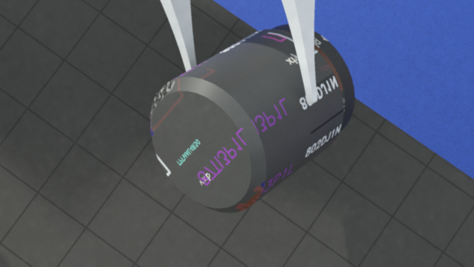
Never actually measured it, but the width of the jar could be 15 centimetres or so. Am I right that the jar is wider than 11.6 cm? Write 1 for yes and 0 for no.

0

